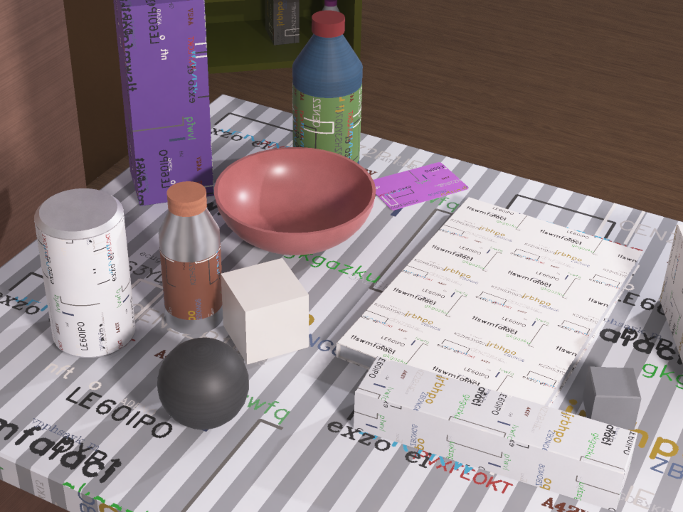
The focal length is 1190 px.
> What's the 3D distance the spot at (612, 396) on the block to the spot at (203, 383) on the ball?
29.5 centimeters
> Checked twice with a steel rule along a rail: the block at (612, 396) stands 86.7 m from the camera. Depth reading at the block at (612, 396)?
86.7 m can't be right. It looks like about 86.7 centimeters.
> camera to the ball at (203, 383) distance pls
83.5 centimeters
